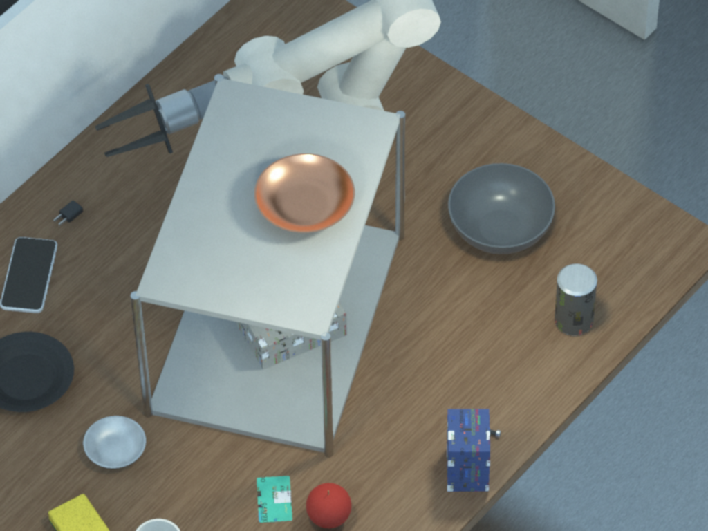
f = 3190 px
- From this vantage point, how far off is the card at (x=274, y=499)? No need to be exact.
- ~5.2 m
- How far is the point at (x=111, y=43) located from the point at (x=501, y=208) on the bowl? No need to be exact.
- ~0.7 m
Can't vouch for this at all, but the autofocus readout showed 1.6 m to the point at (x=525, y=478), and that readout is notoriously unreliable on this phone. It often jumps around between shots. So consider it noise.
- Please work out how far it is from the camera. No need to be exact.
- ~6 m
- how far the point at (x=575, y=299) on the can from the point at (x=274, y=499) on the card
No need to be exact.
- ~0.6 m
